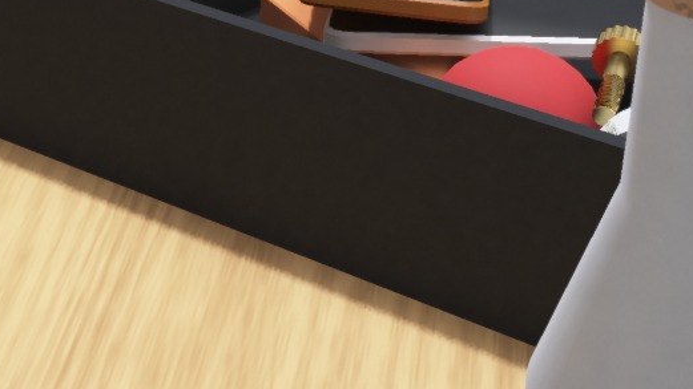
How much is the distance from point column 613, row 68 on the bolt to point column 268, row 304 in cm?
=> Measured in 3D, the distance from point column 613, row 68 on the bolt to point column 268, row 304 is 14.1 cm.
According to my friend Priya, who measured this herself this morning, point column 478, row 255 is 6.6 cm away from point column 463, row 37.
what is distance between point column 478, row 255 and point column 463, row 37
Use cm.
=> In the real scene, point column 478, row 255 and point column 463, row 37 are separated by 6.6 cm, point to point.
